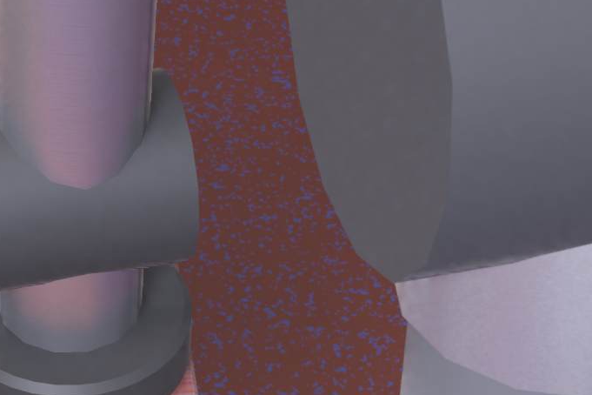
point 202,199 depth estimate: 2493 millimetres
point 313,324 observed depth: 2347 millimetres
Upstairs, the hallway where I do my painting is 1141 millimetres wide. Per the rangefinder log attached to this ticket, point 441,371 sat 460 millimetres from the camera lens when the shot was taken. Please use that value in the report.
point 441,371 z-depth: 460 millimetres
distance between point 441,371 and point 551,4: 113 millimetres
